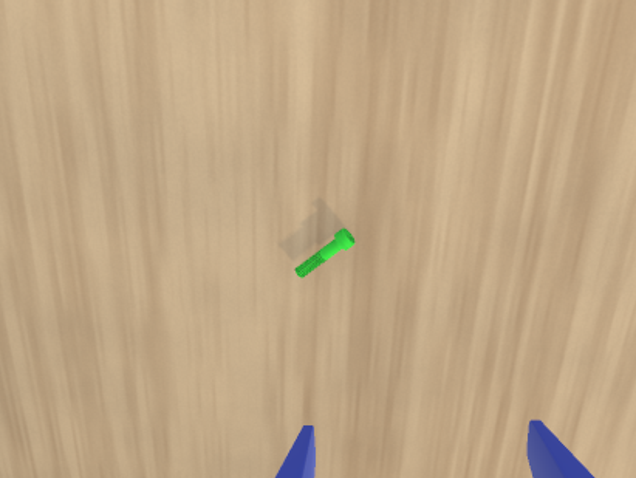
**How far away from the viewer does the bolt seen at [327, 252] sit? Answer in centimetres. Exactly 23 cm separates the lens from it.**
23

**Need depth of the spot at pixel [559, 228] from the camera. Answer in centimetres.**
22

